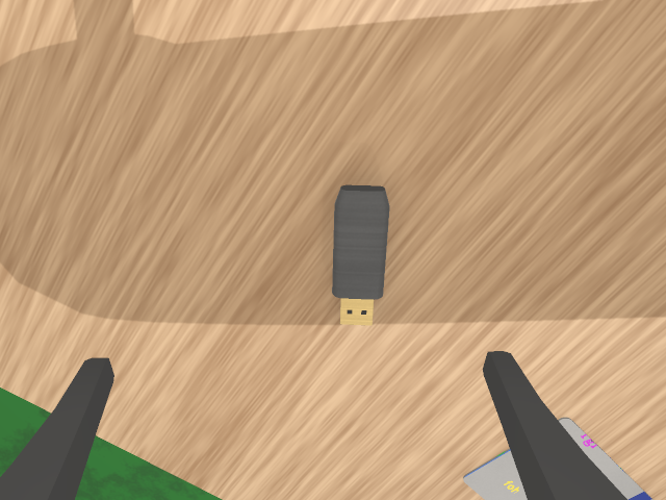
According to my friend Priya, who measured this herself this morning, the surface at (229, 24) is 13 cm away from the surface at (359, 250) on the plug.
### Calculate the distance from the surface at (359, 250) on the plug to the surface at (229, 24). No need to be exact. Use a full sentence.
The surface at (359, 250) on the plug and the surface at (229, 24) are 13 cm apart.

